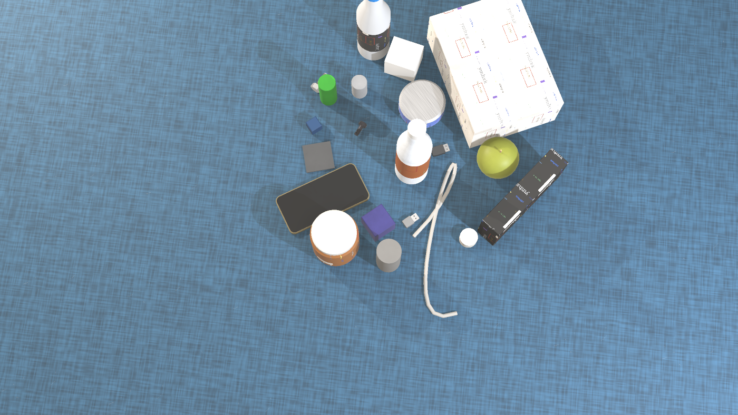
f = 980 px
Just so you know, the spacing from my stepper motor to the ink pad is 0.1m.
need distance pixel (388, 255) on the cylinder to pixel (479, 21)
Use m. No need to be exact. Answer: 0.5m
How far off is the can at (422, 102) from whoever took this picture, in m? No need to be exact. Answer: 1.8m
